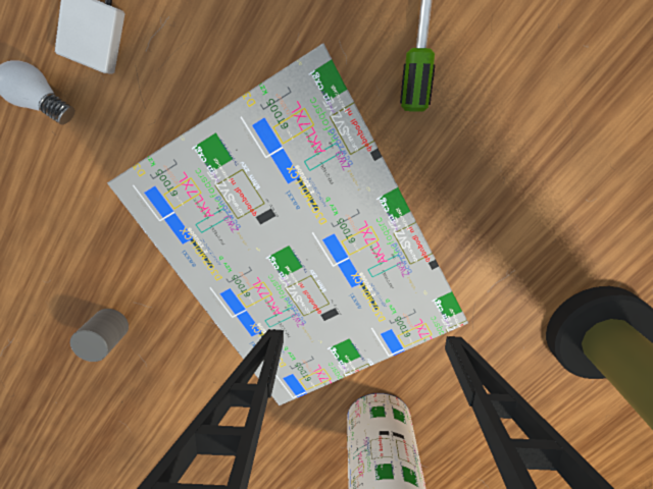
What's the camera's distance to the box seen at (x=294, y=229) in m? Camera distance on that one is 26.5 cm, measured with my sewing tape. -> 0.265
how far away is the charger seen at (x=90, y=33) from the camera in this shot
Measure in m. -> 0.284
